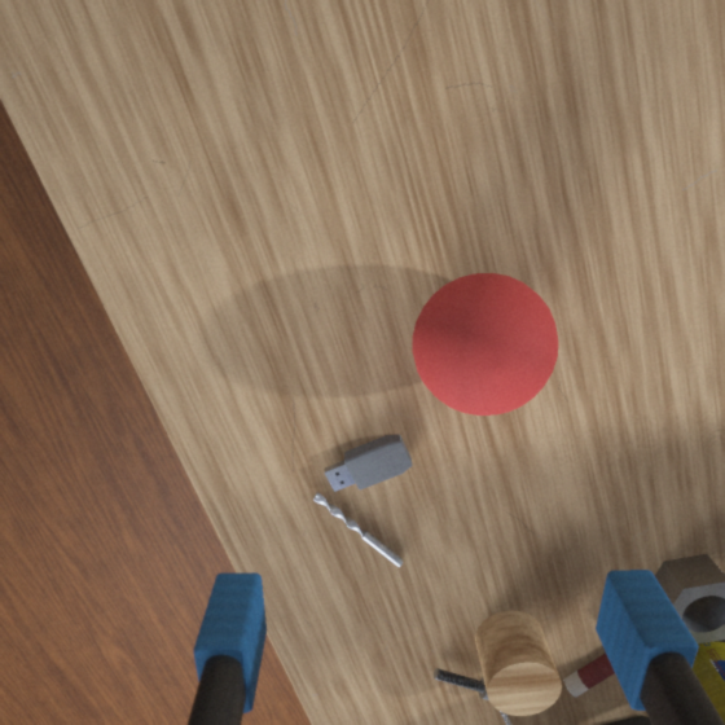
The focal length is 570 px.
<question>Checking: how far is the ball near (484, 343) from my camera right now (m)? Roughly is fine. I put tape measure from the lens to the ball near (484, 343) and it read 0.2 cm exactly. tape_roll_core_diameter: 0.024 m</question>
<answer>I think there's been a mix-up: it looks like 0.2 m, not 0.2 cm.</answer>
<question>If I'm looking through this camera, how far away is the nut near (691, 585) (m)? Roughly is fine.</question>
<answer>0.28 m.</answer>
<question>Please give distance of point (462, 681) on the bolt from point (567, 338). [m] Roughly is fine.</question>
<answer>Roughly 0.21 m.</answer>
